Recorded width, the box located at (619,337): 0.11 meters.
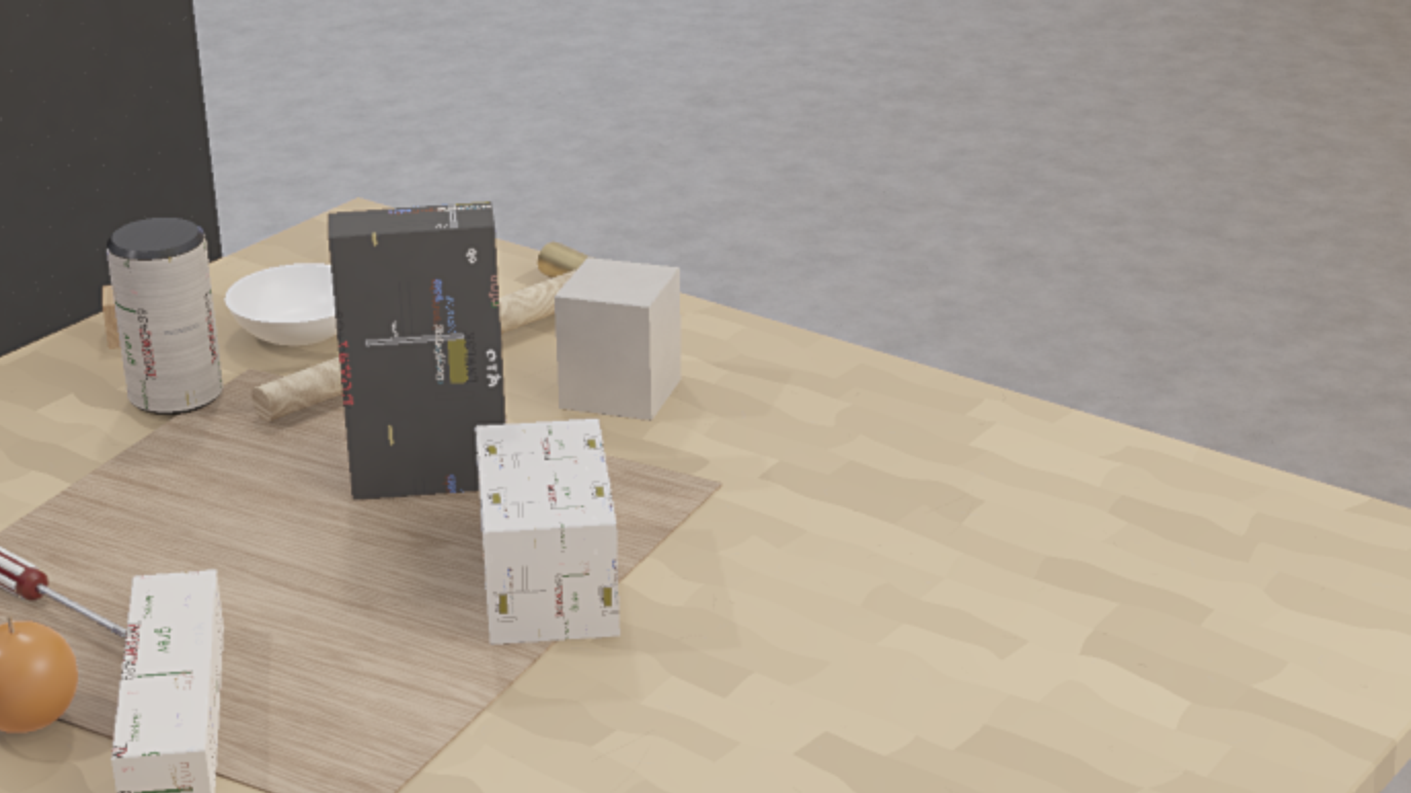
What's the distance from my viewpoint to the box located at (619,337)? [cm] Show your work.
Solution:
Physical size ≈ 11.0 cm (as stated)
Opposite edges: (557, 338), (678, 338)
Size in pixels = 678 - 557 = 121 px
Focal length ≈ 2360 px
Depth = focal length · physical size / size in pixels = 2360 · 11.0 / 121 = 214.5 cm
